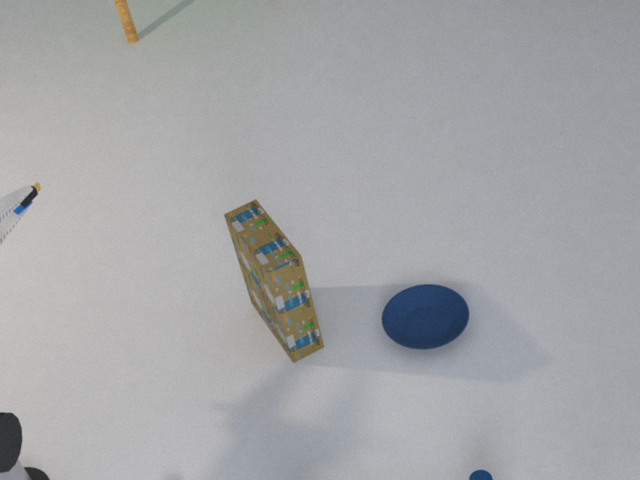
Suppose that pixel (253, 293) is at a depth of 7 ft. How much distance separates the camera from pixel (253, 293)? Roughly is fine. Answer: 7 ft
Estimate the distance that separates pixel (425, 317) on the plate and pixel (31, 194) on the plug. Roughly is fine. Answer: 3 ft
